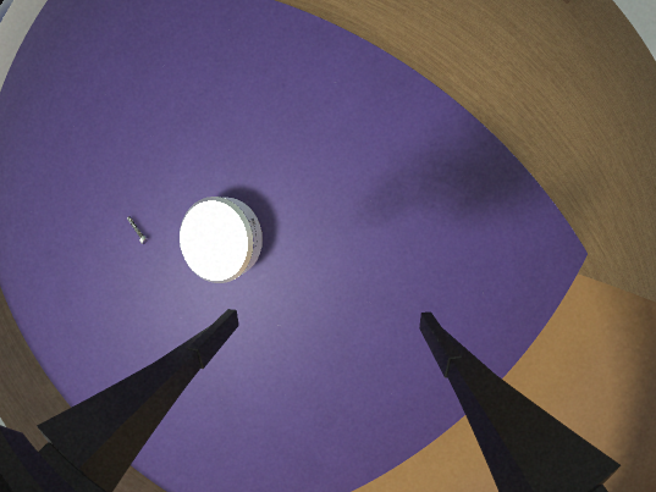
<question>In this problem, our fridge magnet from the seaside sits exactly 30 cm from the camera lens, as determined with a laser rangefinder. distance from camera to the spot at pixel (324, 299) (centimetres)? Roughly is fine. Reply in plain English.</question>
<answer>The spot at pixel (324, 299) is at a depth of 26 cm.</answer>
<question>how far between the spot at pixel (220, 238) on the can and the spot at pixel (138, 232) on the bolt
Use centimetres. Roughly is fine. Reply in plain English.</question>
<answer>The spot at pixel (220, 238) on the can and the spot at pixel (138, 232) on the bolt are 14 cm apart.</answer>
